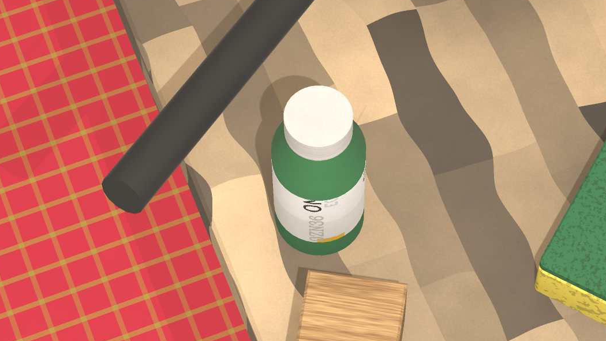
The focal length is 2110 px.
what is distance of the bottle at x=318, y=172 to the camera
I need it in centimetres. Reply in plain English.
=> Looks like 92 centimeters.
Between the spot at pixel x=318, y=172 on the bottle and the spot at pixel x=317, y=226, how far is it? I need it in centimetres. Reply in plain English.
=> ~4.7 centimeters
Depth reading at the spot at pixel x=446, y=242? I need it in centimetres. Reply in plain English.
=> About 99.2 centimeters.
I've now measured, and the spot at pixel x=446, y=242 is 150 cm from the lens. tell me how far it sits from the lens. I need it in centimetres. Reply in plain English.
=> 150 centimeters from the camera.
